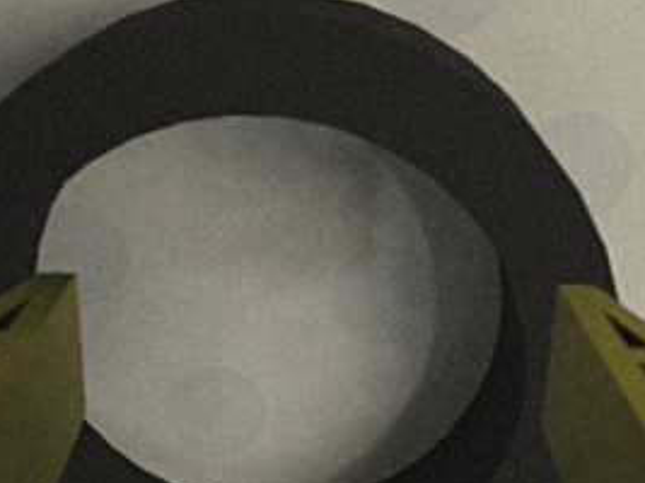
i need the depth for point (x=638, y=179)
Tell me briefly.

About 6 inches from the camera.

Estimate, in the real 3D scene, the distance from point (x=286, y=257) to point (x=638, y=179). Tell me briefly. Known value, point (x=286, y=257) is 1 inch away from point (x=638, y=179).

Straight line: 1 inch.

